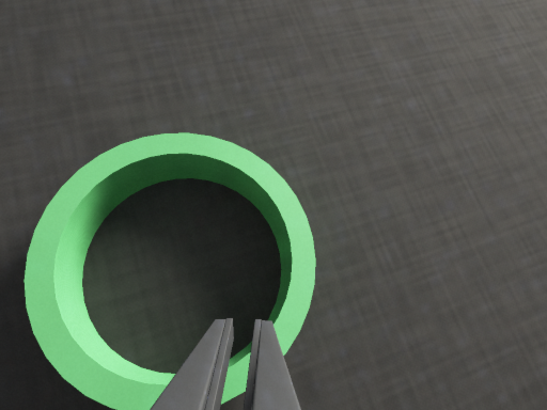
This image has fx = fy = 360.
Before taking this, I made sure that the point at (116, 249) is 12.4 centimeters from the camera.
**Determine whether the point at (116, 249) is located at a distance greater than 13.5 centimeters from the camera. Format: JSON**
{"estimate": false}

